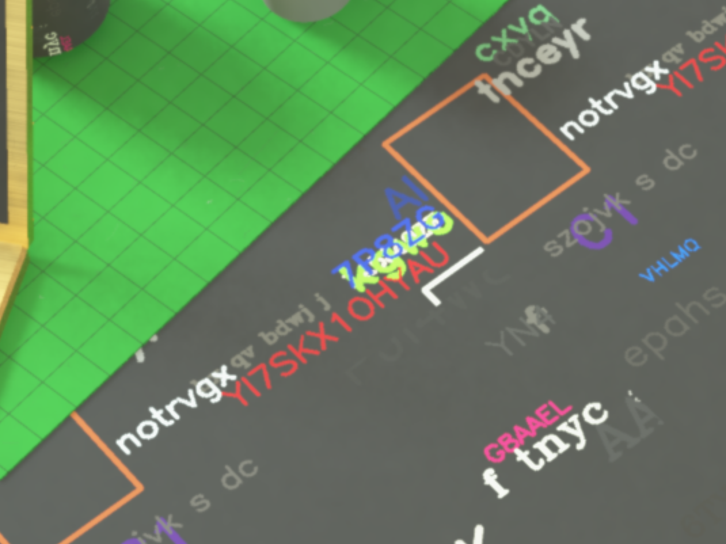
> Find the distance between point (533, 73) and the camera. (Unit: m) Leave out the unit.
1.56
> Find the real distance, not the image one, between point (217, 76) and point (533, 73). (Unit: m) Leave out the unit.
0.15
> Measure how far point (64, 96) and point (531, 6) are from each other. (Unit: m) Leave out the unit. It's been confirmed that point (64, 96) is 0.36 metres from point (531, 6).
0.36
